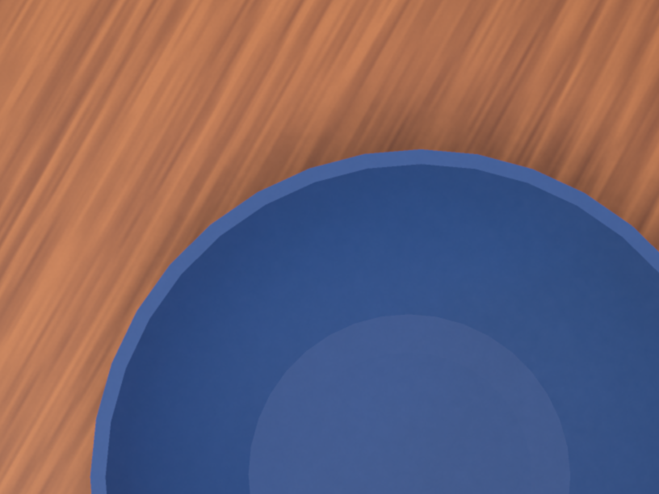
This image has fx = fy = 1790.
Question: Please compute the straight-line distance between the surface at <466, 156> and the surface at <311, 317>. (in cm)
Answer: 5.4

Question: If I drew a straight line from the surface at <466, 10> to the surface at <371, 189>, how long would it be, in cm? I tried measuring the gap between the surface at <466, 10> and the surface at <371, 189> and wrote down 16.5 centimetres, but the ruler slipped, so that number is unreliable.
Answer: 6.1

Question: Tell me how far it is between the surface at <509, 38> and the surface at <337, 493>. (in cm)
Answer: 10.9

